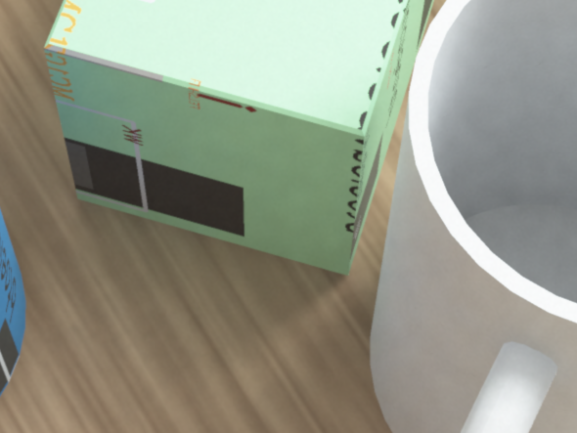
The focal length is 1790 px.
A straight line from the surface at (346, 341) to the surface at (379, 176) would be 0.041 meters long.
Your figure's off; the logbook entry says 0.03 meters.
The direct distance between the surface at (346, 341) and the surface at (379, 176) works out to 0.03 meters.
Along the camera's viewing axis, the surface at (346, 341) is 0.287 meters out.
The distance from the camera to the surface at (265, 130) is 0.252 meters.
